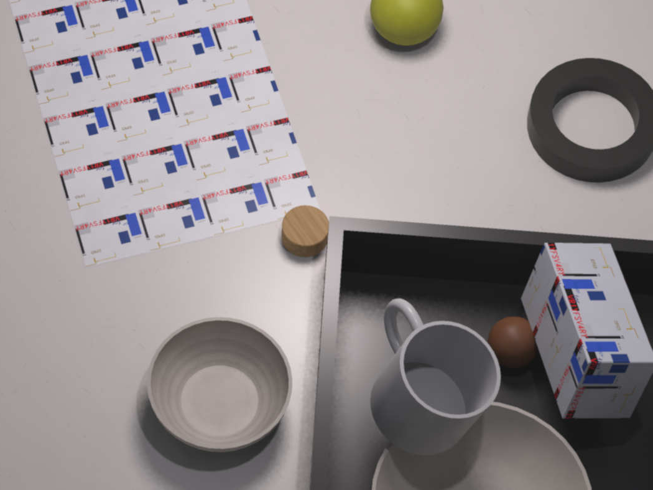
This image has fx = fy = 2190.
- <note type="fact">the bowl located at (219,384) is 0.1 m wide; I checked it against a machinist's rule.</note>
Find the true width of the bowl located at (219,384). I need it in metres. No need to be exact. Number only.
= 0.1
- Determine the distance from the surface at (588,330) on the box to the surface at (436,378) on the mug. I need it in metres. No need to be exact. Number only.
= 0.1
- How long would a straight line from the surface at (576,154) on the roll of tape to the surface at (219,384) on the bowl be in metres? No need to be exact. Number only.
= 0.3
